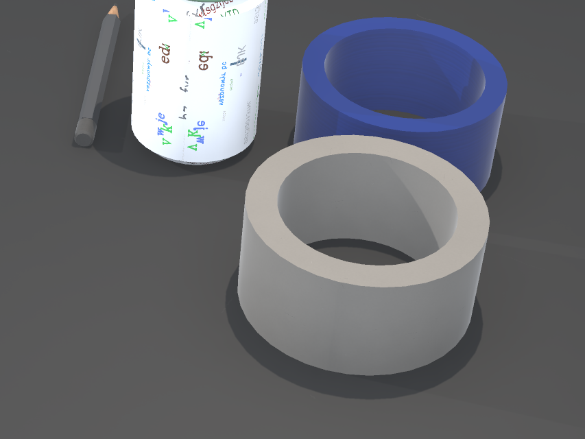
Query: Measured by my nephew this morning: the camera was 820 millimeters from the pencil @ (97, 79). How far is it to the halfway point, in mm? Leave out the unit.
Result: 410
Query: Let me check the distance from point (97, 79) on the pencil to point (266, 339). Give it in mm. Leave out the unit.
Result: 193
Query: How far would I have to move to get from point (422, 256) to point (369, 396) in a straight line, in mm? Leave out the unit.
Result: 90
